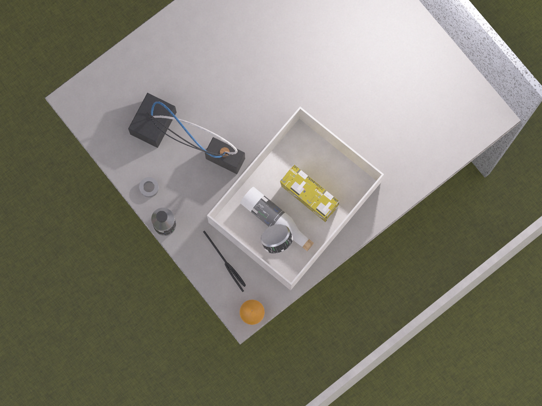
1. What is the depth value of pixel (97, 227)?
That's 5.16m.
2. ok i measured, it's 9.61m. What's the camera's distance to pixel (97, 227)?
That's 9.61m.
